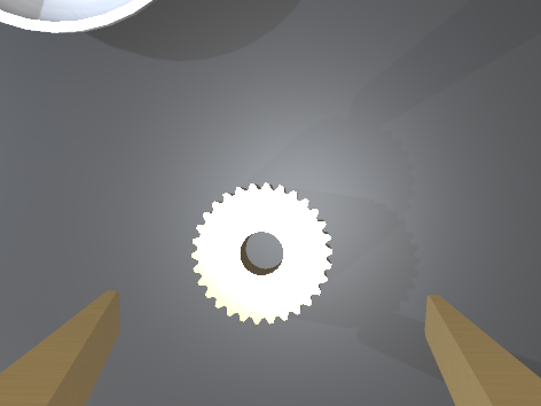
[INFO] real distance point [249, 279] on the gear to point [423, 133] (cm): 7
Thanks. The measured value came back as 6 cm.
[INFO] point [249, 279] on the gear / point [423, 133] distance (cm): 6
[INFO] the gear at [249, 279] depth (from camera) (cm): 17
